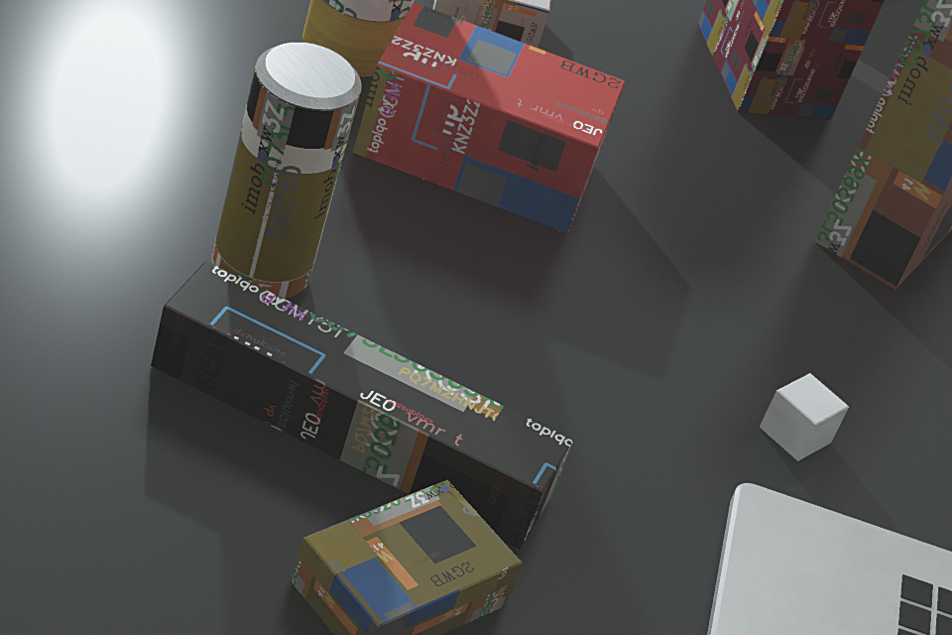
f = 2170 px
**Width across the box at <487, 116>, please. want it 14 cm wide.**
around 13.3 cm

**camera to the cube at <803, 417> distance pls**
around 113.7 cm

